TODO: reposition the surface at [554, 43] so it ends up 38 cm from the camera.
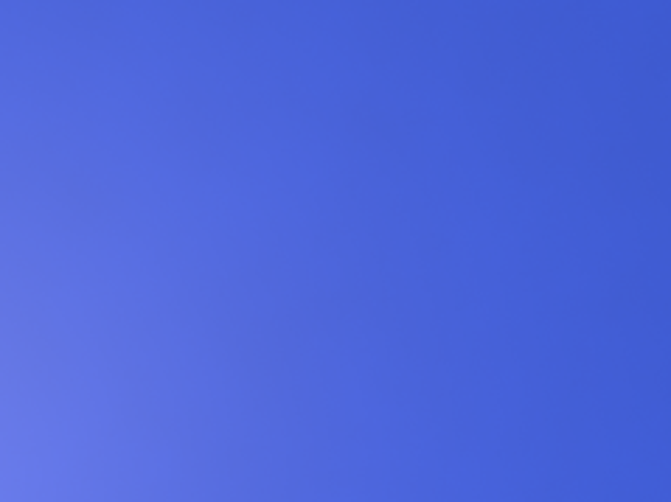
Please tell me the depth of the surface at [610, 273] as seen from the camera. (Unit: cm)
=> 27.8 cm
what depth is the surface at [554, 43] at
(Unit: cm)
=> 27 cm
